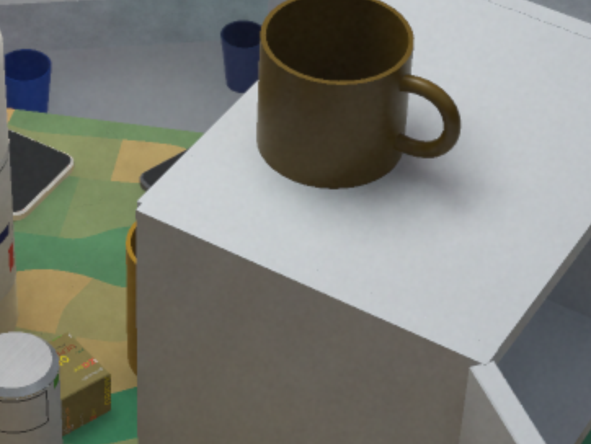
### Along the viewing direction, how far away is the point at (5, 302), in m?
1.442 m

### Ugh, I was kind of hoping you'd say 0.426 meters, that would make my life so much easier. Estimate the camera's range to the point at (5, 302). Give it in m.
1.442 m

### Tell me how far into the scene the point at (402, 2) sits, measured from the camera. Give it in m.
1.365 m

